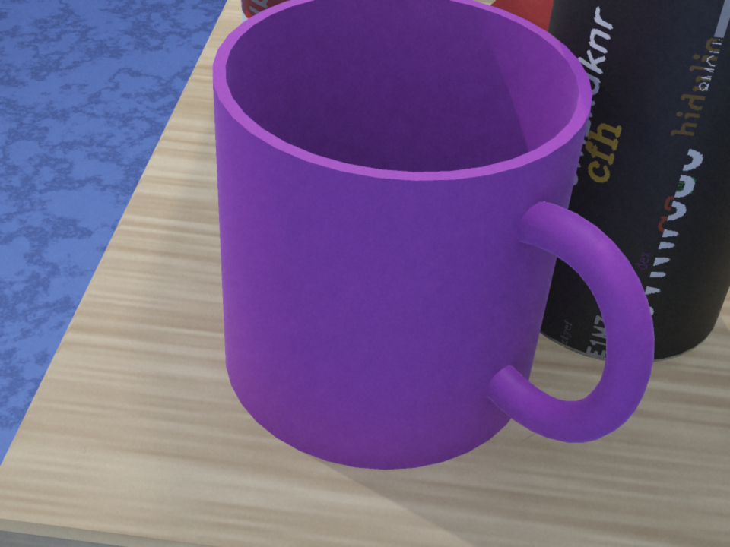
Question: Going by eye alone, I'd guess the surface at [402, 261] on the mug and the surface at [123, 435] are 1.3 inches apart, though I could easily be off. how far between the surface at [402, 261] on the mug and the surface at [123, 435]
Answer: About 3.8 inches.

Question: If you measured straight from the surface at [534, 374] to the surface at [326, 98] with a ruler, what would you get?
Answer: About 3.9 inches.

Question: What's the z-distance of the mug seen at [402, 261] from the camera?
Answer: About 8.7 inches.

